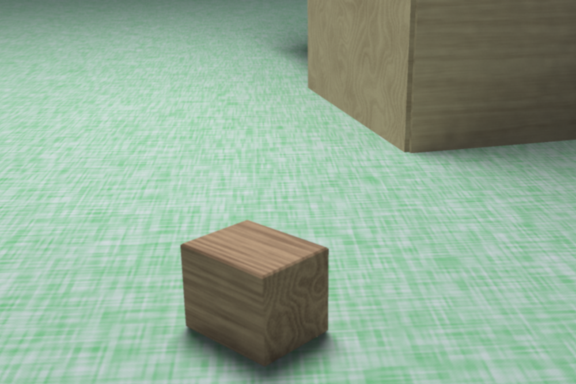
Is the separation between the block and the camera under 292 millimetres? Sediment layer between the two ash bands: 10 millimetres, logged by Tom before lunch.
yep

